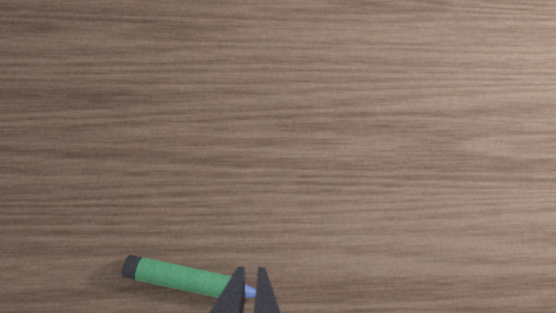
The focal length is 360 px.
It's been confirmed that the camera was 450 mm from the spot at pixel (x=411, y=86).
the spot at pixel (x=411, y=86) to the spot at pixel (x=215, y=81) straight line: 241 mm.
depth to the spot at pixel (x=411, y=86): 450 mm.
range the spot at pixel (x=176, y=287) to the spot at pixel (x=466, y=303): 307 mm.
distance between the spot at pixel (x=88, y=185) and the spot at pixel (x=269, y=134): 206 mm.
